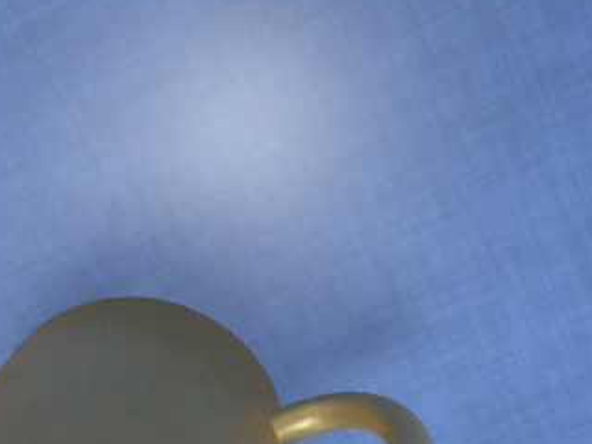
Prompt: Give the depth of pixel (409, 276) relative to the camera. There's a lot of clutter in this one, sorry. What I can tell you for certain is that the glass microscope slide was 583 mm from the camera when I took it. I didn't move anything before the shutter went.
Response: about 265 mm

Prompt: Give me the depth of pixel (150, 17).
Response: about 248 mm

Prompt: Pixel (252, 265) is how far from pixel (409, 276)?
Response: about 44 mm

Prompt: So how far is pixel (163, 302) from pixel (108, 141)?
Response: about 47 mm

